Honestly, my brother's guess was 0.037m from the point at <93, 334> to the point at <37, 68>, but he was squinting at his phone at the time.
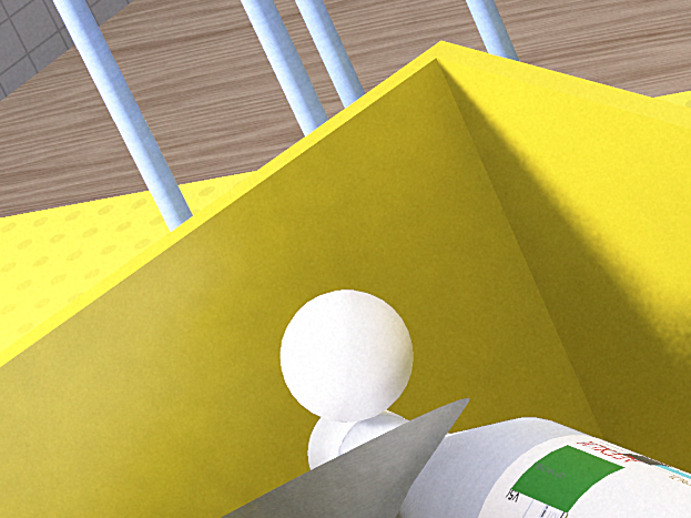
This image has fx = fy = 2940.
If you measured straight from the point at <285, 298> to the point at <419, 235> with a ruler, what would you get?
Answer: Approx. 0.052m.
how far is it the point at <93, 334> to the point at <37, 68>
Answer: Approx. 2.853m.
